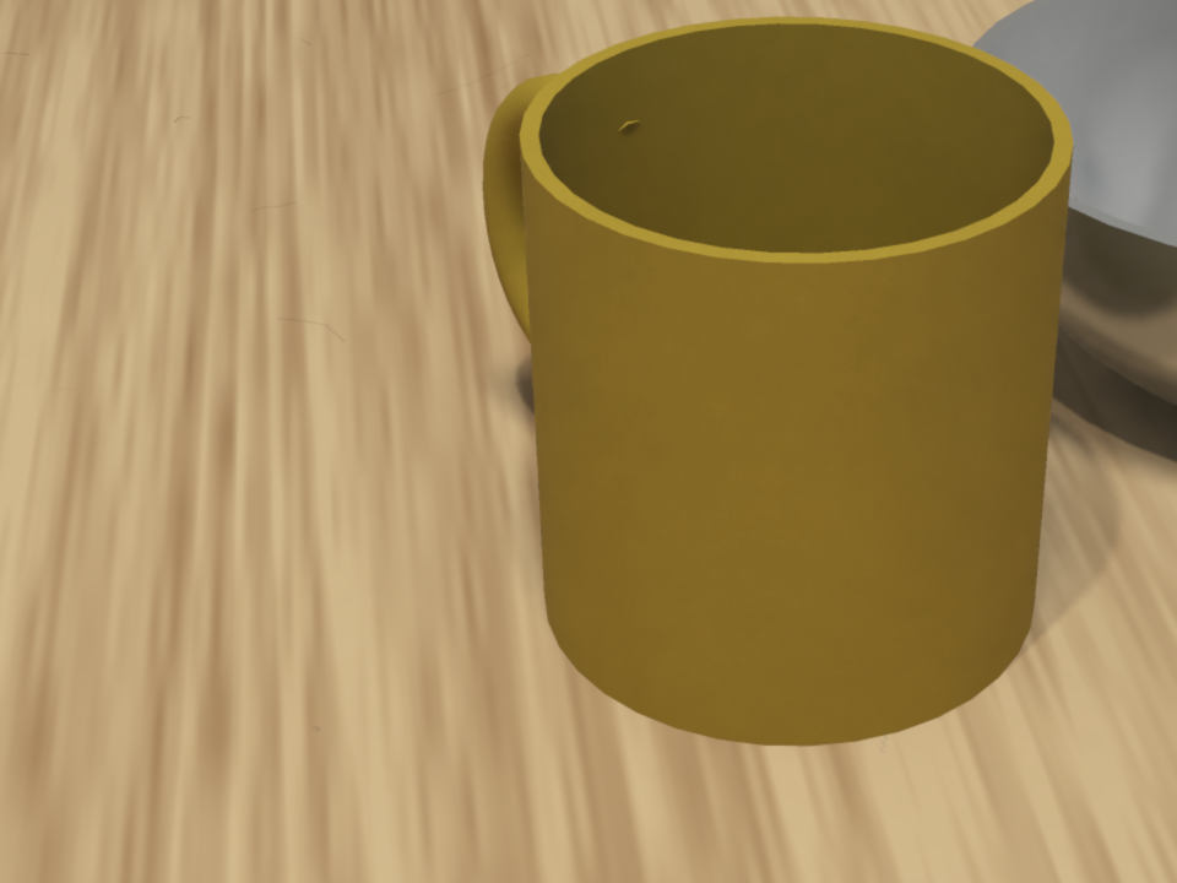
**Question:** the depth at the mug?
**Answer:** Approximately 36.5 centimetres

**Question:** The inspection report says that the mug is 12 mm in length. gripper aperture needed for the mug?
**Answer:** Approximately 8.4 centimetres

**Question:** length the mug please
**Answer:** About 12.5 centimetres, going by the photo. Is 12 mm a typo?

